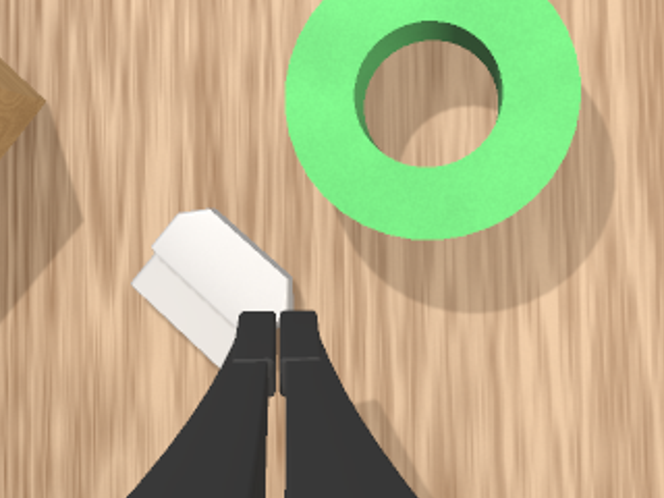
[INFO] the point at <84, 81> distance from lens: 8 in
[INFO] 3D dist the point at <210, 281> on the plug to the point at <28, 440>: 3 in
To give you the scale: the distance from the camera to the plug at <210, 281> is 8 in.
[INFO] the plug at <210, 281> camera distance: 8 in
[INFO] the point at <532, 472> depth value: 8 in
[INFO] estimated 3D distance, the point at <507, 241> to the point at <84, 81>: 5 in
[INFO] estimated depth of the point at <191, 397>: 8 in
